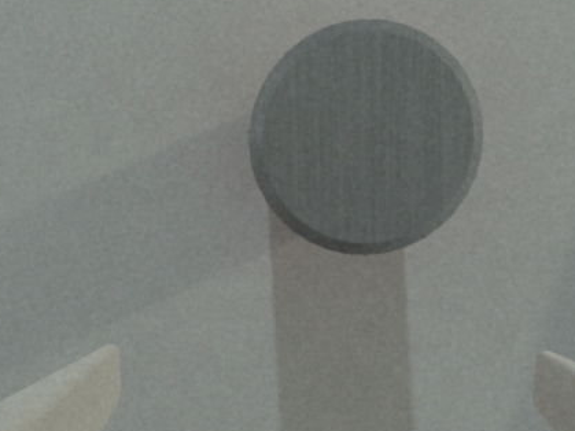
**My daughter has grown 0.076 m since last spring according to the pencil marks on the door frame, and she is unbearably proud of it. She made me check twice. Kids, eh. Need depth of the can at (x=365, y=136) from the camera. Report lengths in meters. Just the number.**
0.148

